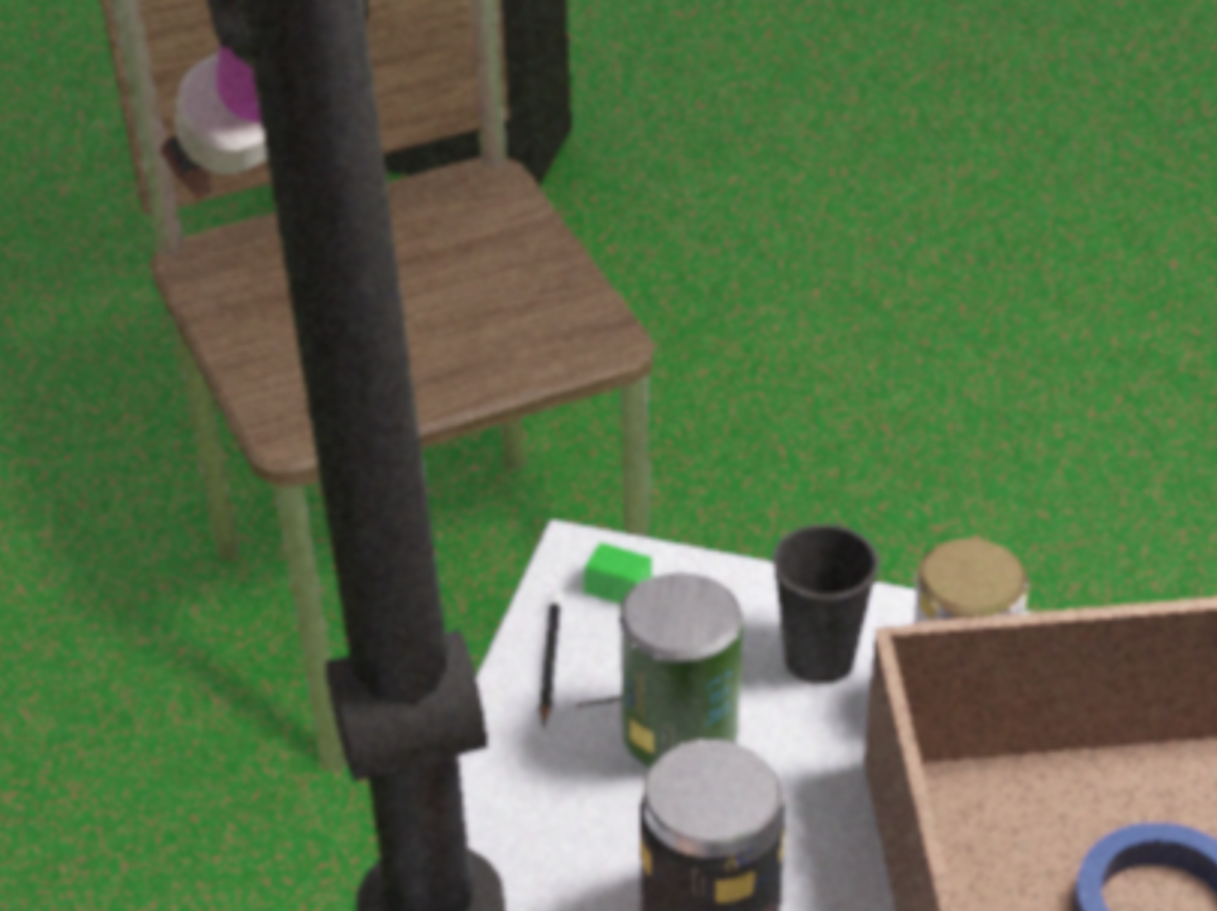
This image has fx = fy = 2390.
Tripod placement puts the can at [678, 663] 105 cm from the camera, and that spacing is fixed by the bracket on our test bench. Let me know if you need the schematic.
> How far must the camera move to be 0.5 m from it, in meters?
0.55 m
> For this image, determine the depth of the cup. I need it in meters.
1.11 m
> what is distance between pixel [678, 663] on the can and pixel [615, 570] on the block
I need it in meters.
0.13 m
